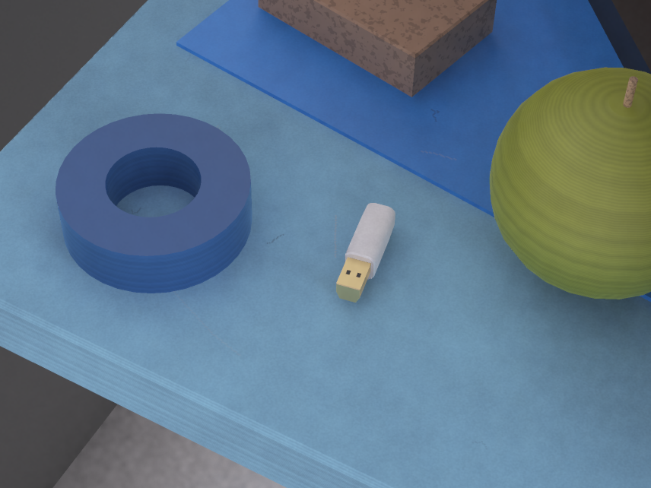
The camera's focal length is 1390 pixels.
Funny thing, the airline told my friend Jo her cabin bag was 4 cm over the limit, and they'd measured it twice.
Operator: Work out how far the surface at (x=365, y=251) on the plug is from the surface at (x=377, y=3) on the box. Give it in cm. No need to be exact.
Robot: 11
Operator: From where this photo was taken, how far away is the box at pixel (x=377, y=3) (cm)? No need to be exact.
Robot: 52
